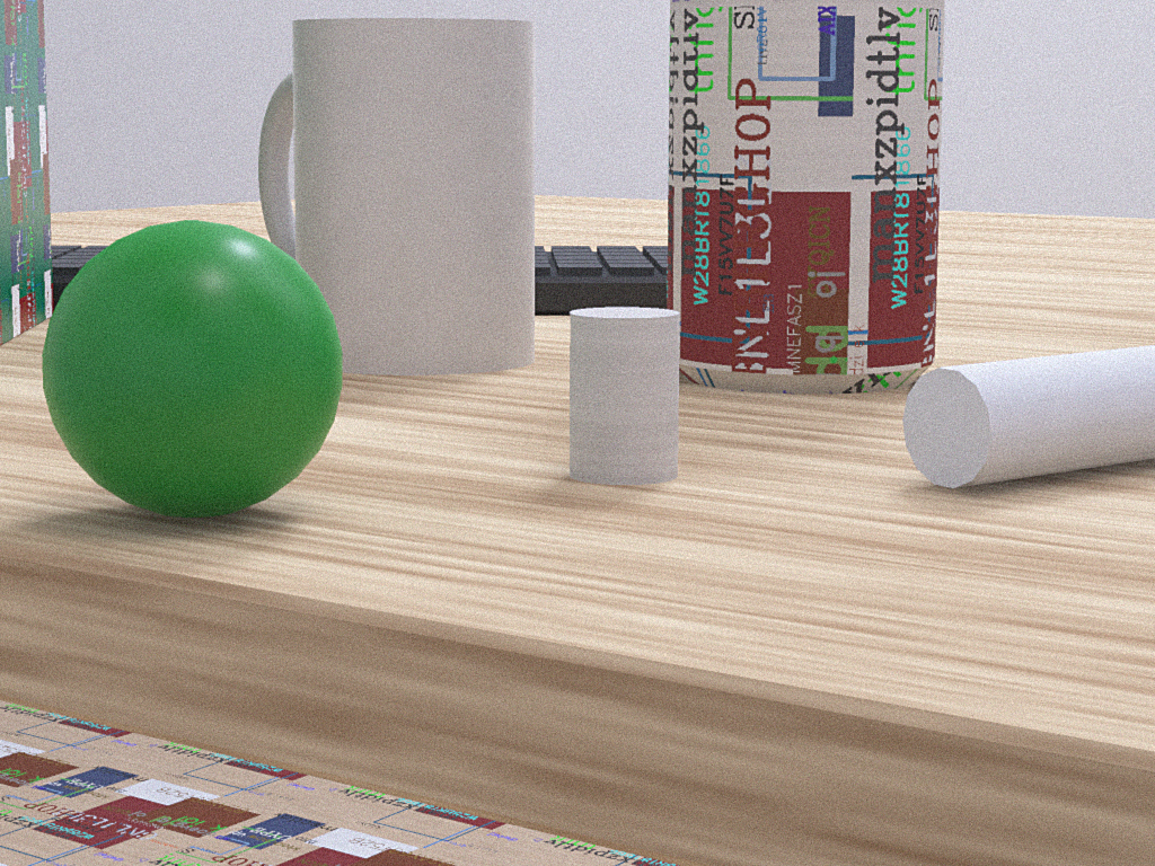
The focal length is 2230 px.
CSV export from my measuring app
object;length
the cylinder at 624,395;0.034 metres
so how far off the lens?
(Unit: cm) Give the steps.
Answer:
Real size ≈ 3.4 cm (as stated)
Edge pixels: (624, 308), (624, 484)
Apparent size = 484 − 308 = 176 px
Distance = focal length × real size / apparent size = 2230 × 3.4 / 176 = 43.1 cm
